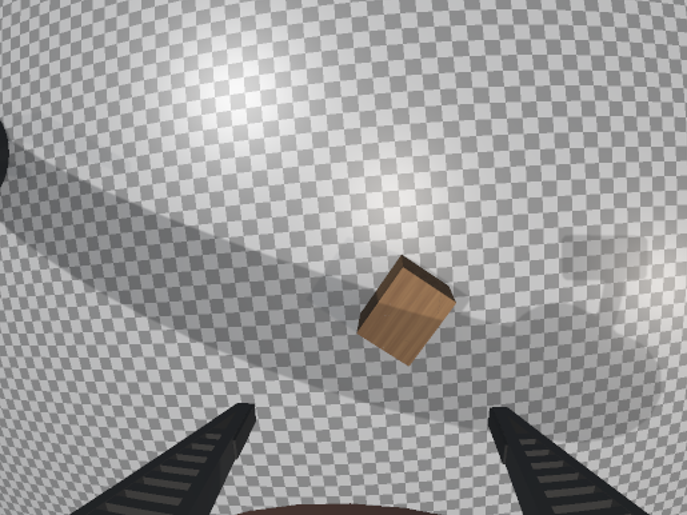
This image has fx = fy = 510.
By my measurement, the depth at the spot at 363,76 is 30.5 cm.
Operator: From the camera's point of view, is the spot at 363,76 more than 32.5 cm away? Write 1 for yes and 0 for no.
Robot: 0
